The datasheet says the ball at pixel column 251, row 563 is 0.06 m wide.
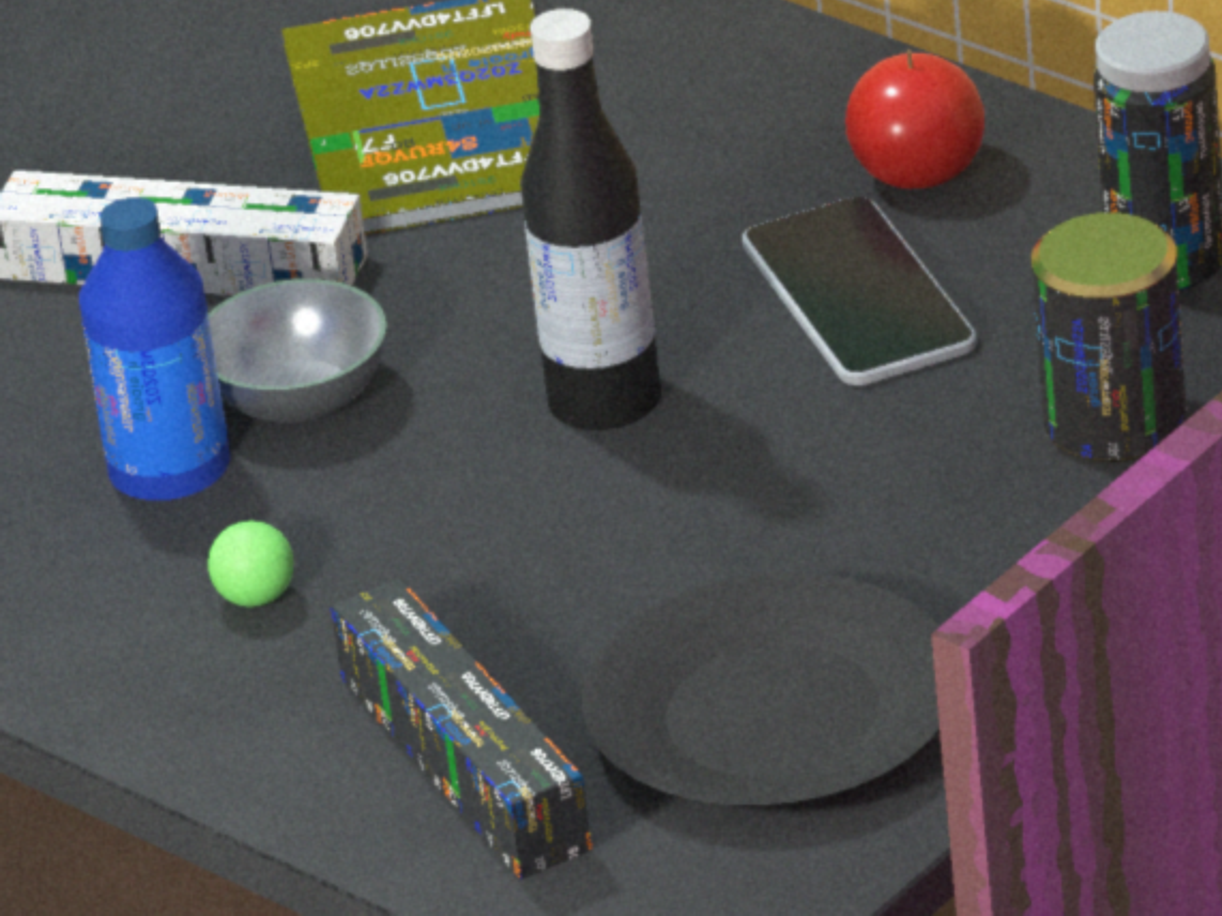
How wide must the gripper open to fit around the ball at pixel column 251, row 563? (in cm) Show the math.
True size ≈ 6.0 cm, as given
So the width is 6.0 cm.
